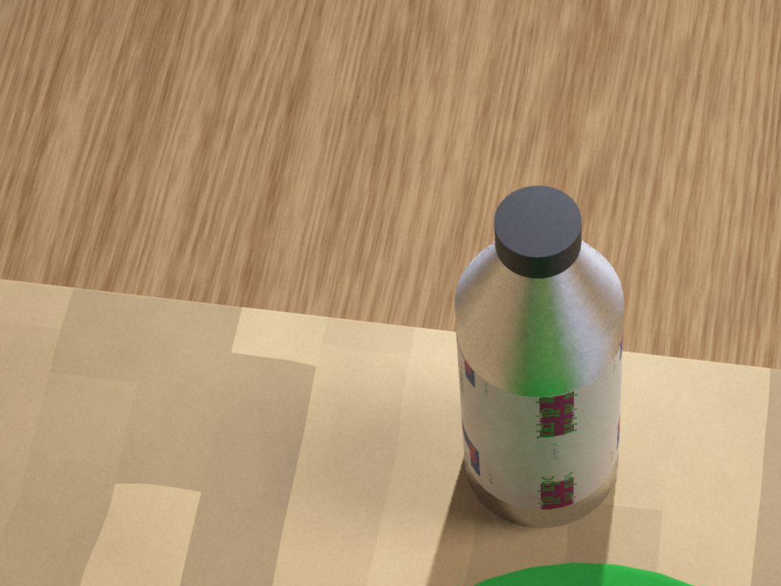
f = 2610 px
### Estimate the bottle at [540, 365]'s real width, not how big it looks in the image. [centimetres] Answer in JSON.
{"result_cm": 5.9}

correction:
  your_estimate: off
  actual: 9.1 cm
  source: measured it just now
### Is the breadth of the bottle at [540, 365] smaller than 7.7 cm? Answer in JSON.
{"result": false}

